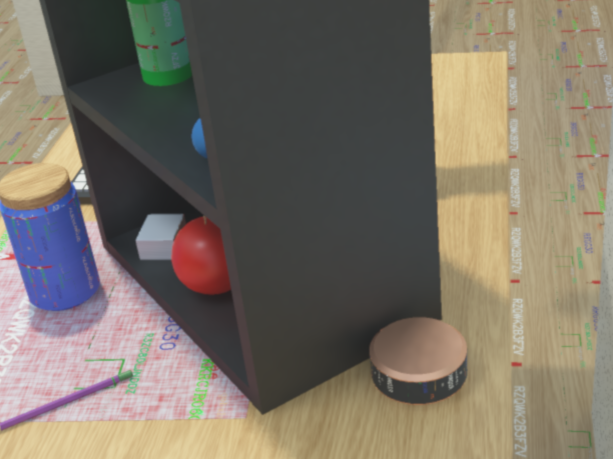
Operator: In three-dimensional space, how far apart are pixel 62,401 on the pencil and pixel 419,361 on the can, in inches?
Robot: 12.7 inches
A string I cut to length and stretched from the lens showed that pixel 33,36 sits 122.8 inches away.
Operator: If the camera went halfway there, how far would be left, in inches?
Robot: 61.4 inches
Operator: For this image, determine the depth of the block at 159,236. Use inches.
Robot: 41.6 inches
